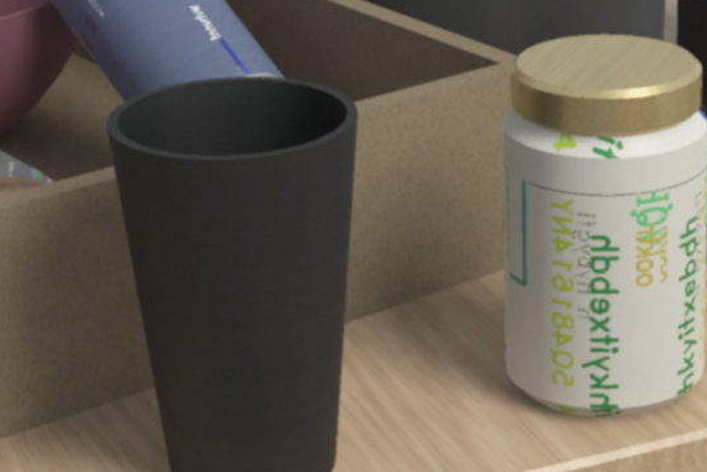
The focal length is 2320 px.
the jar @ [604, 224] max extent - 120 mm
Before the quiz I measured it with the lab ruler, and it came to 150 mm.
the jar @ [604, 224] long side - 150 mm
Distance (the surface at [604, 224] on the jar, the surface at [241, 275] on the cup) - 147 mm
